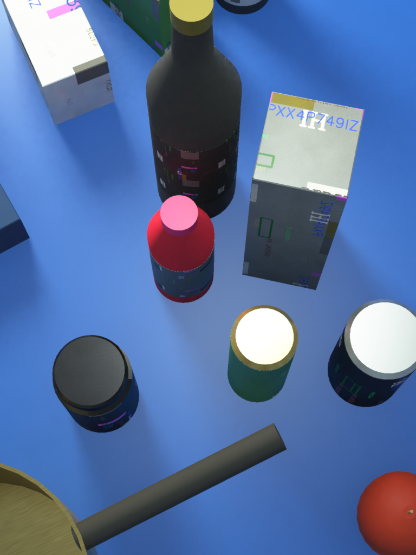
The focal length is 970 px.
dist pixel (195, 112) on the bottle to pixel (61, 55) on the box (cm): 21.9
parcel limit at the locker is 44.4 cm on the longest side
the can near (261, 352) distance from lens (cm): 74.7
